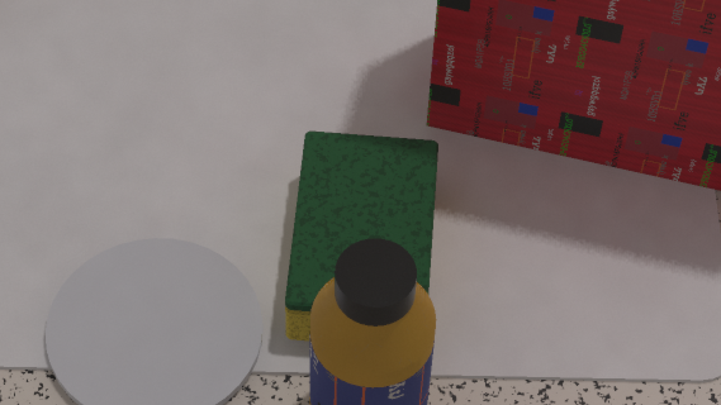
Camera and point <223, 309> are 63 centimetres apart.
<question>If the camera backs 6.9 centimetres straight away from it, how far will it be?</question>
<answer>Going by the figure you gave, it's 69.9 centimetres.</answer>
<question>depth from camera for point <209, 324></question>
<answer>62.6 centimetres from the camera.</answer>
